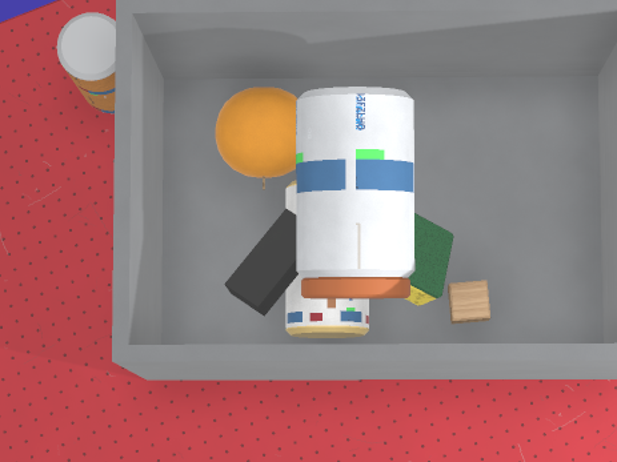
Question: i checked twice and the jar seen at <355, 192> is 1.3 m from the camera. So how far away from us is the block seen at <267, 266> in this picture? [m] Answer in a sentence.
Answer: The depth is 1.4 m.

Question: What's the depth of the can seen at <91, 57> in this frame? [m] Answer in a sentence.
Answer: The camera is 1.38 m from the can seen at <91, 57>.

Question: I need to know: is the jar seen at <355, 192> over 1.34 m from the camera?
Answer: no

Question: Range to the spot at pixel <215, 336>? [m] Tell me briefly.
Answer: 1.48 m from the camera.

